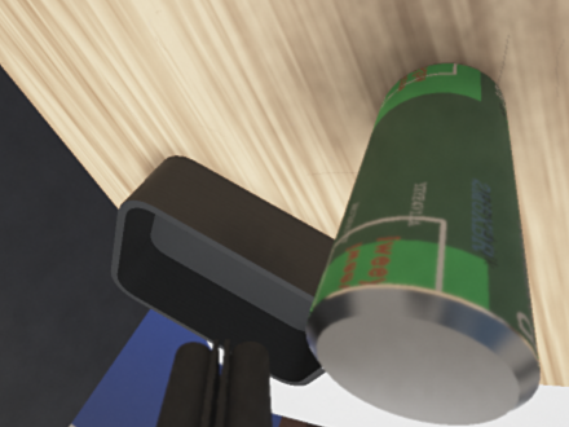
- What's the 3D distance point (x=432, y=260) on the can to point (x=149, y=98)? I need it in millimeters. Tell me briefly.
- It's about 206 millimetres.
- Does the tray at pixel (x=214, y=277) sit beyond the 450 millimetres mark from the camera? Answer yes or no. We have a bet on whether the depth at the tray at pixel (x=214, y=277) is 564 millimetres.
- no
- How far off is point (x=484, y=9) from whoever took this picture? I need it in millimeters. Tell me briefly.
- Roughly 162 millimetres.
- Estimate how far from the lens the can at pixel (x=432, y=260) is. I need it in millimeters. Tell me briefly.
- Around 90 millimetres.
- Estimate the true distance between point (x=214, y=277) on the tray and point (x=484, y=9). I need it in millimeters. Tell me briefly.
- 260 millimetres
